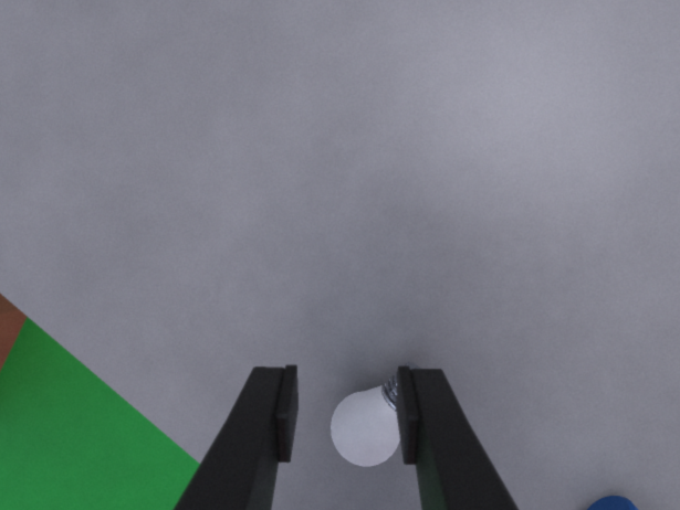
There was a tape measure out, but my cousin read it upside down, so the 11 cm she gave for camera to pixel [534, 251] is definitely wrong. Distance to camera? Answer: approximately 14.3 cm
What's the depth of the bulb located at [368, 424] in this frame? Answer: approximately 14.2 cm
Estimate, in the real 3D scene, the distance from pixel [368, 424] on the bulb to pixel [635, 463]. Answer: approximately 8.2 cm
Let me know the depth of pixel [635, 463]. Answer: approximately 14.3 cm
